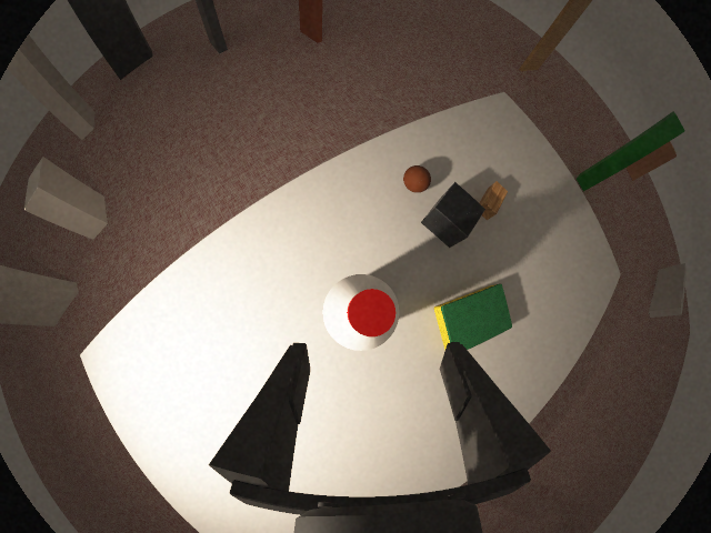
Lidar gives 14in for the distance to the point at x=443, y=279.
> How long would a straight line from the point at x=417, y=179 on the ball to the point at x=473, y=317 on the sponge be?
8.3in
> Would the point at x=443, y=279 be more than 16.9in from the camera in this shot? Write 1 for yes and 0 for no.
0
